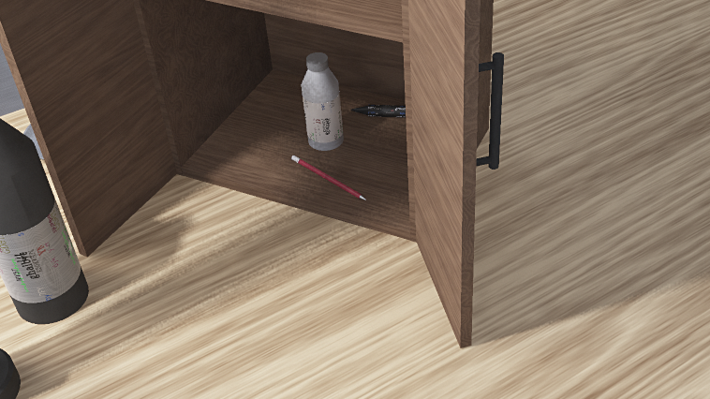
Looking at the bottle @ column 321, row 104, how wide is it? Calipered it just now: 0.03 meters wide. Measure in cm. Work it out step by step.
Actual span = 3.0 cm, as given
There's nothing to calculate: the width is 3.0 cm.
